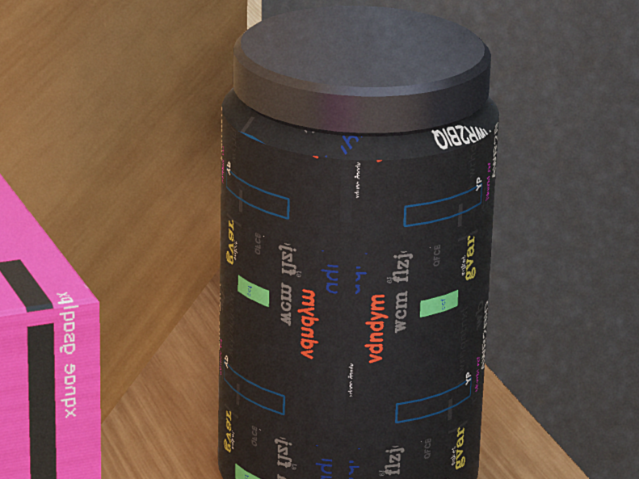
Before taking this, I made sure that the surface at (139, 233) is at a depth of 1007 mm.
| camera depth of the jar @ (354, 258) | 869 mm |
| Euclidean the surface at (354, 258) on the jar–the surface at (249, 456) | 93 mm |
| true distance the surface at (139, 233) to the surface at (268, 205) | 144 mm |
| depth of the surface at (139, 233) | 1007 mm |
